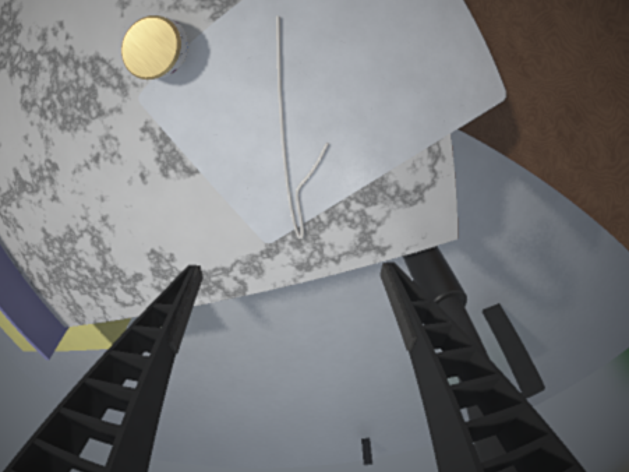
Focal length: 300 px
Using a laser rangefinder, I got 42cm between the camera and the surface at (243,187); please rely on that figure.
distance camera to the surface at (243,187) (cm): 42
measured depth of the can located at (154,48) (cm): 27
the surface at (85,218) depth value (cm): 43
